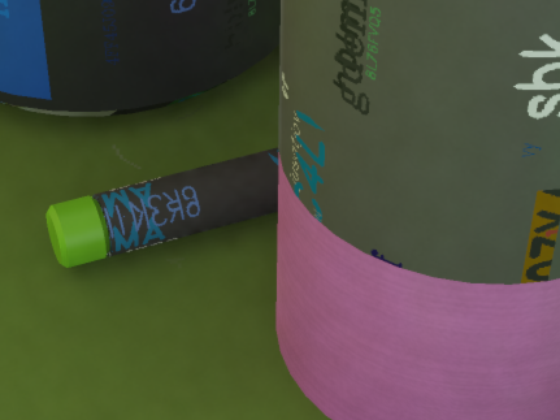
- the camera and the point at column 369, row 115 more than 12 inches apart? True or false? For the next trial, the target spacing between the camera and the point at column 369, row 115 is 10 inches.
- false
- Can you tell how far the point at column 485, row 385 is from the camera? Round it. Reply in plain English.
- Looks like 8 inches.
